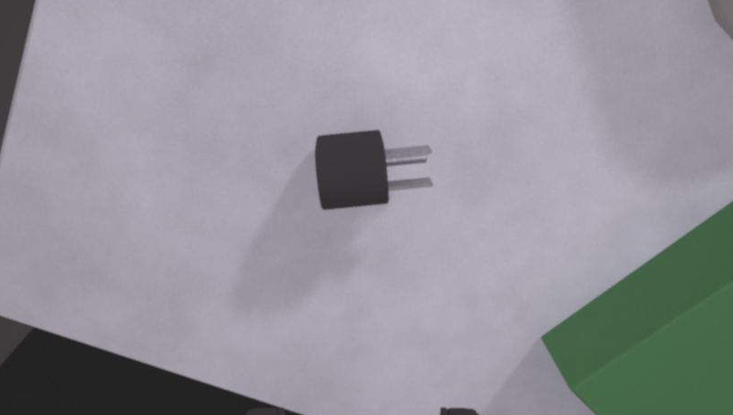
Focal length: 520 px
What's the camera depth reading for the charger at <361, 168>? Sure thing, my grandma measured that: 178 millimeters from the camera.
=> 178 millimeters from the camera.
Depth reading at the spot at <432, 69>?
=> The camera is 200 millimeters from the spot at <432, 69>.
